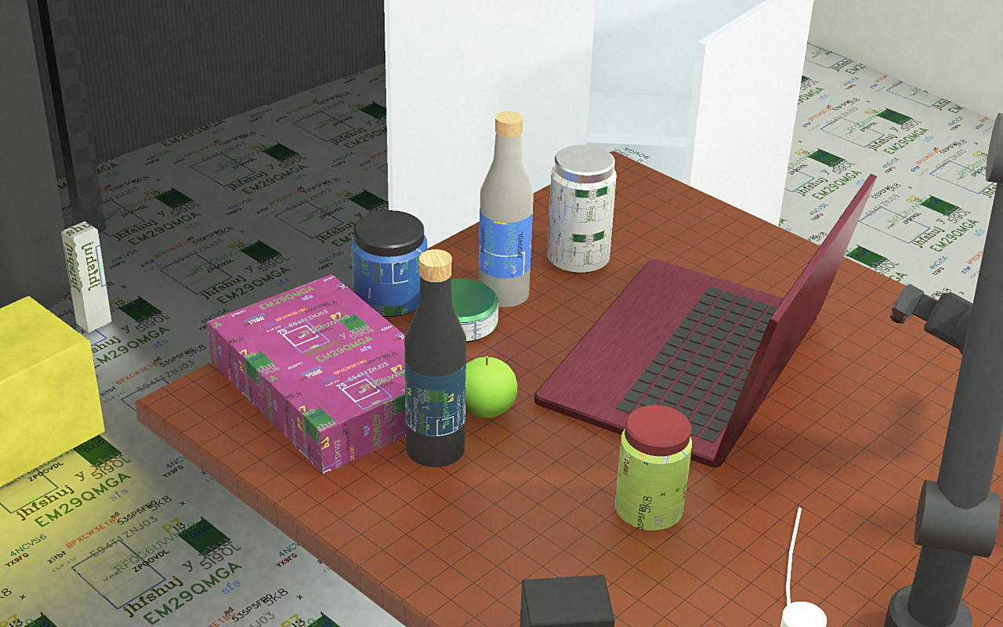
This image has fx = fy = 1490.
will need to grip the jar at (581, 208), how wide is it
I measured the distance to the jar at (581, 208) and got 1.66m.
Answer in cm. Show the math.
Depth = 166.0 cm (your figure)
Endpoints: (549, 207), (612, 210)
Apparent size = √((612 - 549)² + (210 - 207)²) = 63 px
Actual size = depth × apparent size / focal length = 166.0 × 63 / 1490 = 7.0 cm
